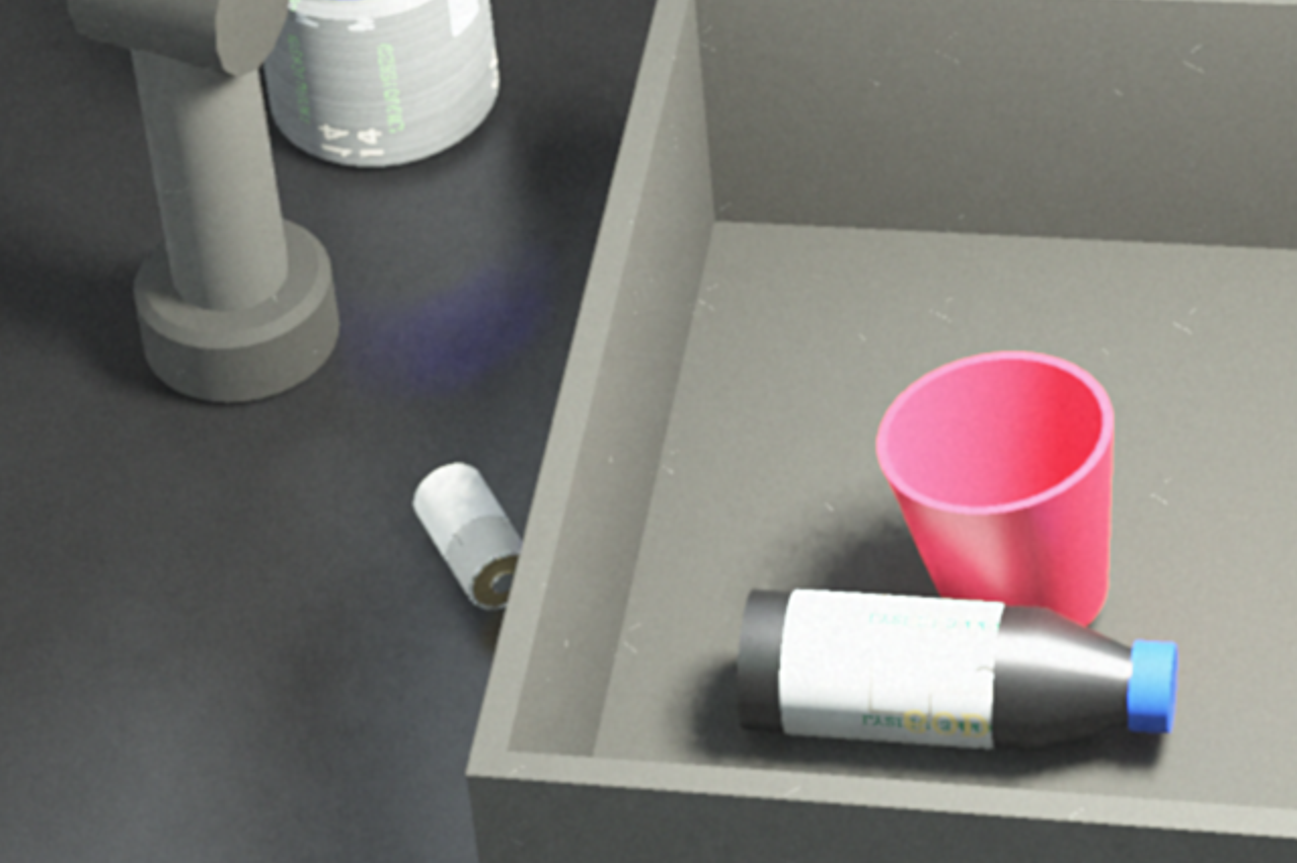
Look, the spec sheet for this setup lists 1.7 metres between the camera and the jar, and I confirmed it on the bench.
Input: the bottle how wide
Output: approximately 0.04 metres
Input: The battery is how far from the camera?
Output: approximately 1.6 metres
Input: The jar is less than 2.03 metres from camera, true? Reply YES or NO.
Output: YES
